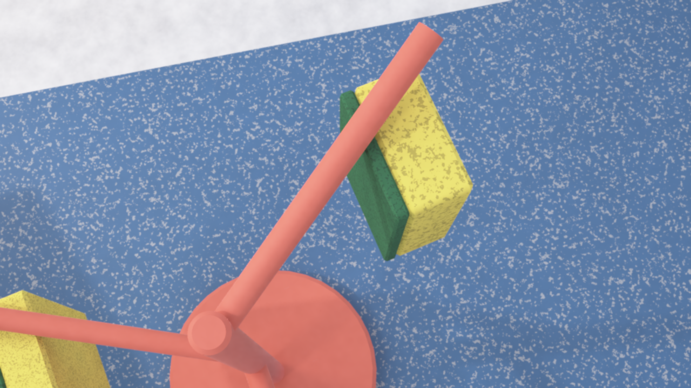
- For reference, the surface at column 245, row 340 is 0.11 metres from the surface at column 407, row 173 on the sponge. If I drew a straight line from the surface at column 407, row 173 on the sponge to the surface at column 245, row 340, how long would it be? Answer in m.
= 0.11
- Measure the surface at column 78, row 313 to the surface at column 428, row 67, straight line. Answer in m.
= 0.346
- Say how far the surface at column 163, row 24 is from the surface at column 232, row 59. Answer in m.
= 0.719
